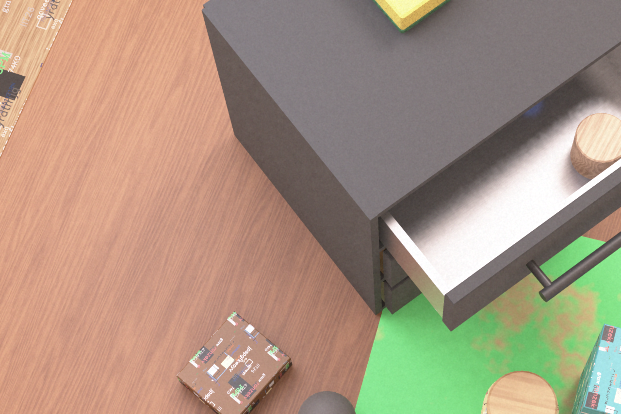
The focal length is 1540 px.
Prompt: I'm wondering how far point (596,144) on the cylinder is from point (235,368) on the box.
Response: 0.41 m

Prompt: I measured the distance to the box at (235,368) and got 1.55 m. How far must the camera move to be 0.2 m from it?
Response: 1.35 m

